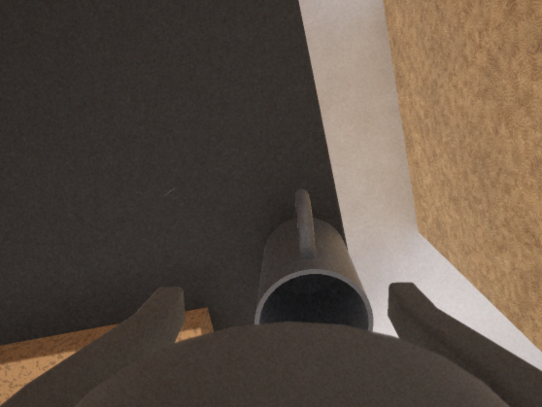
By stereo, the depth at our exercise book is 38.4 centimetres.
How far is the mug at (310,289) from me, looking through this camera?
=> ~35.5 centimetres
